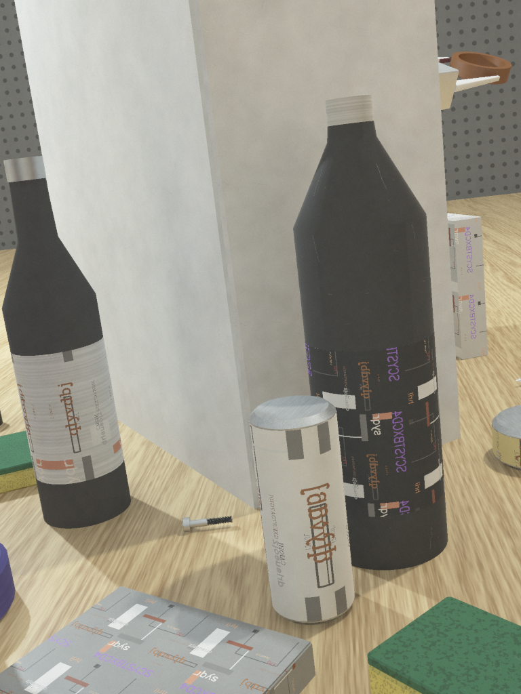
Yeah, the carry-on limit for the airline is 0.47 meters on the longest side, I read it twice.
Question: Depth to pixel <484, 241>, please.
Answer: About 1.972 meters

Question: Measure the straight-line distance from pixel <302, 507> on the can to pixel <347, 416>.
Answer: About 0.08 meters

